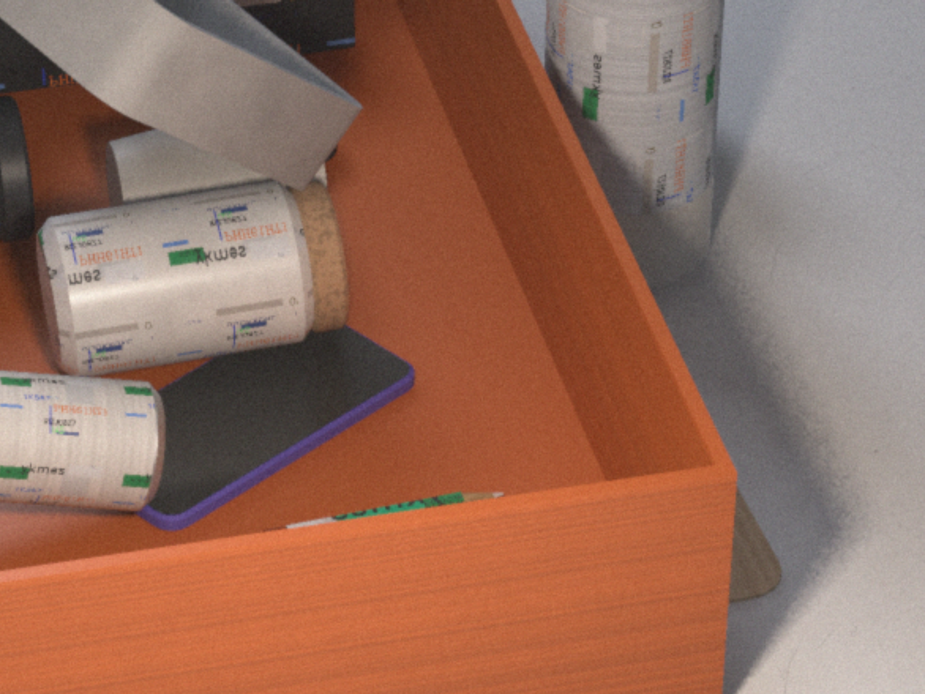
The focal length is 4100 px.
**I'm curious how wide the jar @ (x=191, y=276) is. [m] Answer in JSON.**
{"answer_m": 0.07}

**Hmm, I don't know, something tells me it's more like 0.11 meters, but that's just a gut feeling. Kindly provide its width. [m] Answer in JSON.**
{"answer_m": 0.07}

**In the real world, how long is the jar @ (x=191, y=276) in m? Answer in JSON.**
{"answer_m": 0.13}

